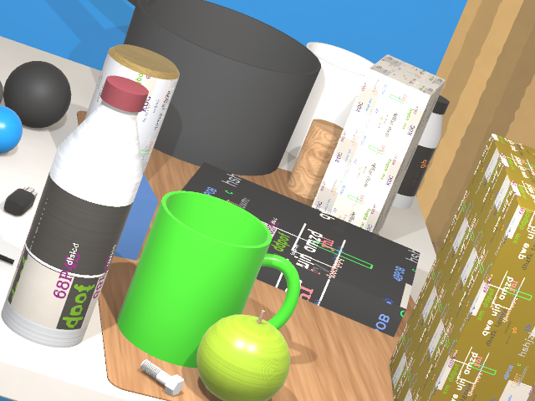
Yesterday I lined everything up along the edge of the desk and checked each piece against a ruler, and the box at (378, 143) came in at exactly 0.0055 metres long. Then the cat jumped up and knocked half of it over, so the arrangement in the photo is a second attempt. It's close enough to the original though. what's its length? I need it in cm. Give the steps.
0.0055 metres can't be right, so I'll go by the picture.
Depth ≈ 146.2 cm
Edges: (344, 220), (411, 65)
Size in pixels = sqrt((411 - 344)^2 + (220 - 65)^2) = 169 px
Focal length ≈ 1520 px
True size = depth * size in pixels / focal length = 146.2 * 169 / 1520 = 16.3 cm
